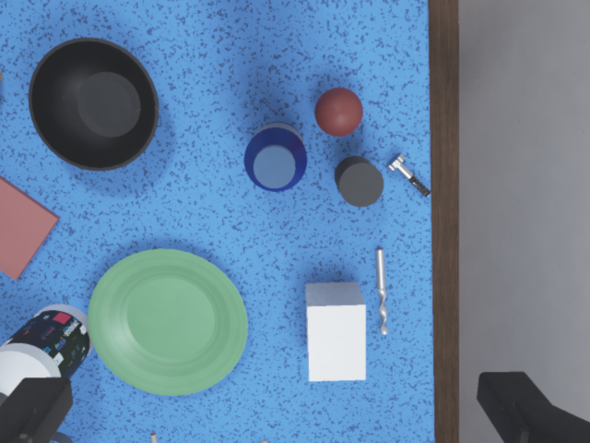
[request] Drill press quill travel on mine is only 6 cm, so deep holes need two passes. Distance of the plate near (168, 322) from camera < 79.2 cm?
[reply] yes
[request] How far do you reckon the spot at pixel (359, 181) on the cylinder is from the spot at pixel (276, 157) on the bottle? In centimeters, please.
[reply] ~10.5 cm
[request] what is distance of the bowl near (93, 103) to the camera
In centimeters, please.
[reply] ~46.8 cm
